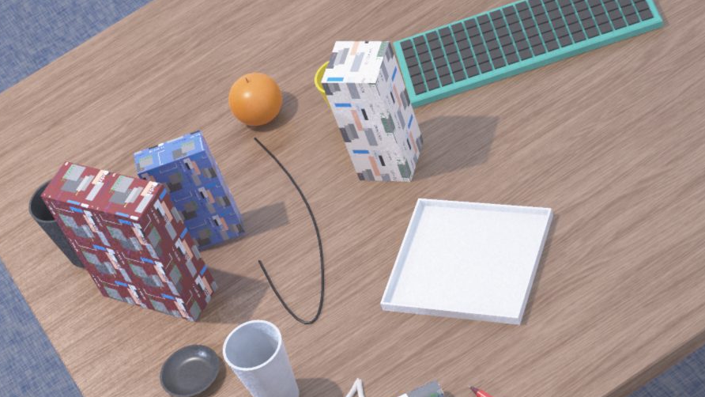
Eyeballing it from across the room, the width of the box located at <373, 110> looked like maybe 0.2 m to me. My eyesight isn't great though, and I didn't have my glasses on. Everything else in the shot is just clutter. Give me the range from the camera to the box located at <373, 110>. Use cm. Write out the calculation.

Actual size ≈ 10.1 cm
Edge pixels: (337, 123), (408, 99)
Size in the image = sqrt((408 - 337)^2 + (123 - 99)^2) = 75 px
Focal length ≈ 1640 px
Distance from the camera = focal length * actual size / size in the image = 1640 * 10.1 / 75 = 220.9 cm
